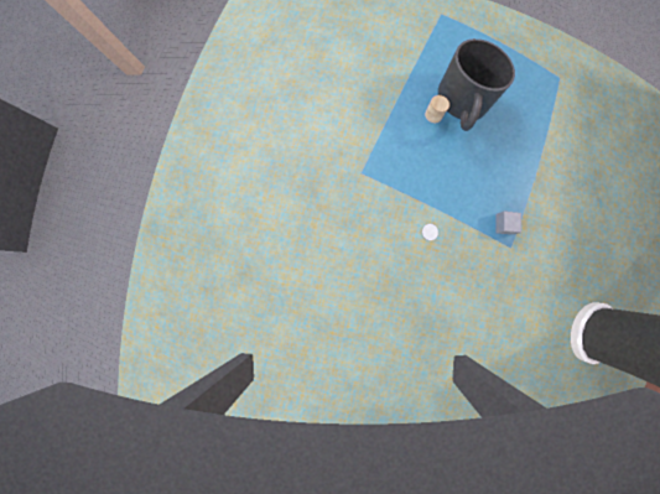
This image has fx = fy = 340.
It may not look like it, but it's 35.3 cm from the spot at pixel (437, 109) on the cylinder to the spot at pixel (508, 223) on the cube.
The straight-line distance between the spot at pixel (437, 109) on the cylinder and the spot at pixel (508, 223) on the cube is 35.3 cm.
